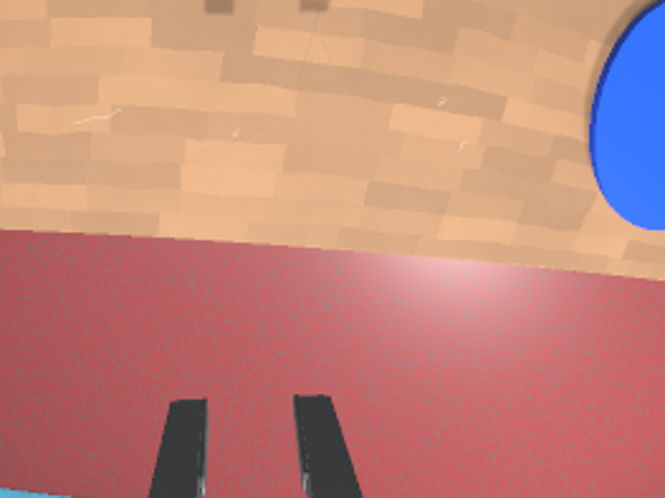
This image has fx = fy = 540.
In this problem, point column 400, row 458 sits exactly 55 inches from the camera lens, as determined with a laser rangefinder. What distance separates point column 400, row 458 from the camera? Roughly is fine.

55 inches

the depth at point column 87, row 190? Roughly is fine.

approximately 7 inches

